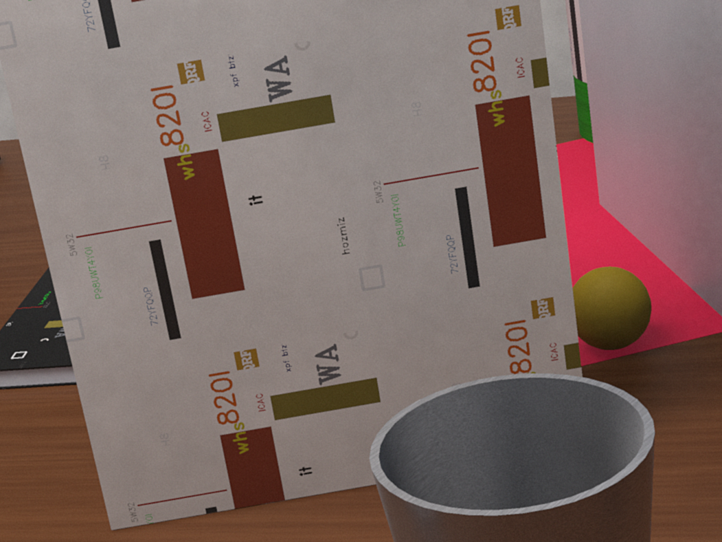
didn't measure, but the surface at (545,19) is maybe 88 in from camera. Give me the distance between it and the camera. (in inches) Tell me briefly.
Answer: The surface at (545,19) sits about 57 in away.
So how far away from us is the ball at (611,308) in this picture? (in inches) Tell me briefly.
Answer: It's 33 in away.
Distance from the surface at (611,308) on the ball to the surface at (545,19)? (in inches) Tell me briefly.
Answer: Around 26 in, point to point.
